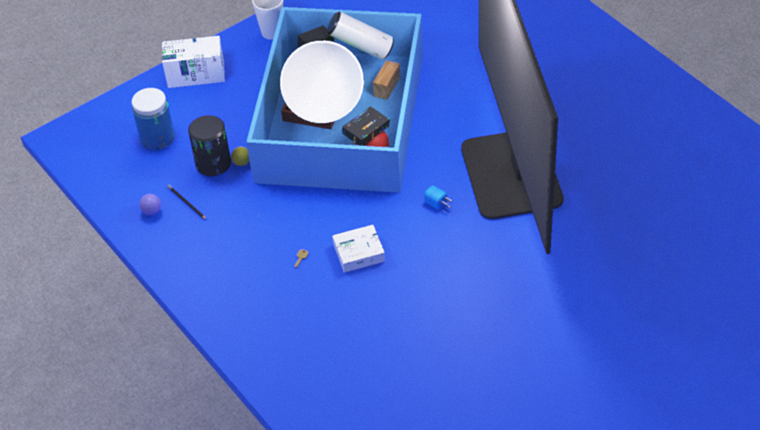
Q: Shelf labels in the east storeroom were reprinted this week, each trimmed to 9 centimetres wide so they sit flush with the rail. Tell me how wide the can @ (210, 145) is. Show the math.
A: Depth ≈ 295.0 cm
Edges: (192, 149), (226, 142)
Size in pixels = √((226 - 192)² + (149 - 142)²) = 35 px
Focal length ≈ 1480 px
True size = depth × size in pixels / focal length = 295.0 × 35 / 1480 = 7.0 cm
